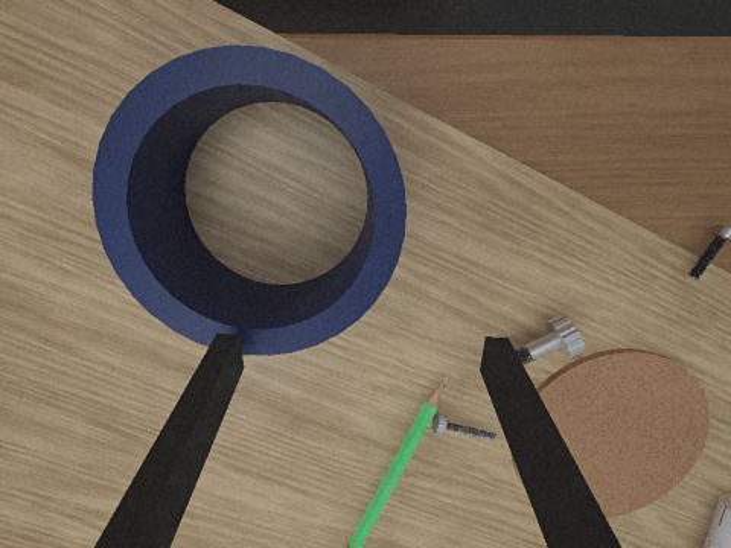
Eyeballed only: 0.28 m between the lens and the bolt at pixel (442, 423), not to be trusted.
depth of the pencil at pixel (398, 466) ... 0.21 m.
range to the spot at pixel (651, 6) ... 0.98 m.
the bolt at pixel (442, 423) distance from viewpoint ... 0.2 m.
